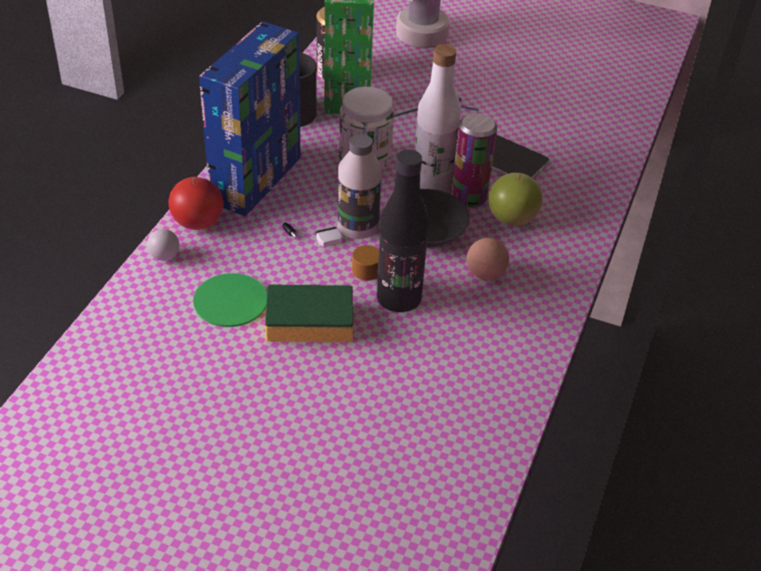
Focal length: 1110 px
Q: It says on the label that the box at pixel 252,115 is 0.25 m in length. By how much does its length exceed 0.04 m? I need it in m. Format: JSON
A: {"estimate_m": 0.21}
